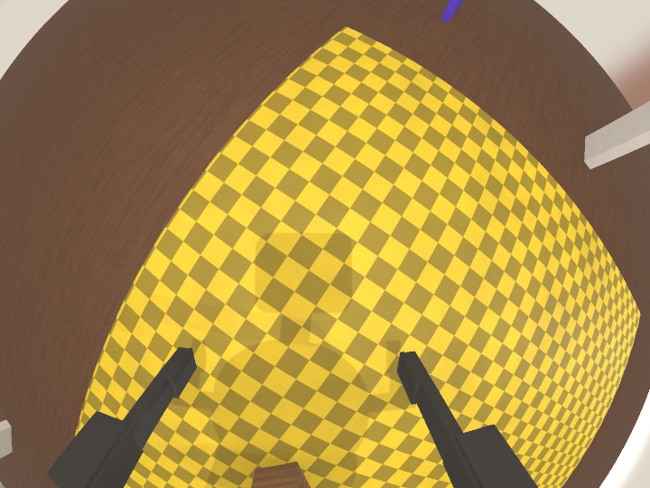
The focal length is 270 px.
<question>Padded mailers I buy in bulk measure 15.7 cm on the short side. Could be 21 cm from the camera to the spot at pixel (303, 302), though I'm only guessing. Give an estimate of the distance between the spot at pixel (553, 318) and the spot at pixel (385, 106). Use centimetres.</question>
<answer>21 centimetres</answer>
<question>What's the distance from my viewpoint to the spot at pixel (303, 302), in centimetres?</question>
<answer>14.4 centimetres</answer>
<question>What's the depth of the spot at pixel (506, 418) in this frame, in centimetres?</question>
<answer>14.4 centimetres</answer>
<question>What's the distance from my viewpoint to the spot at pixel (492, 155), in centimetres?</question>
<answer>16.7 centimetres</answer>
